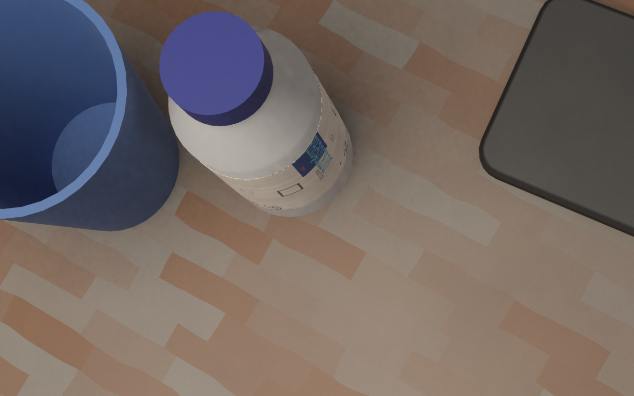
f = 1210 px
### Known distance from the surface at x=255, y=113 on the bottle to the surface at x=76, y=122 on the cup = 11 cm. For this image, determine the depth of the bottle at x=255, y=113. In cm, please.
27.3 cm

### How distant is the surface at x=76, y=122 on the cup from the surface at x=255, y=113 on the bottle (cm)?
11 cm

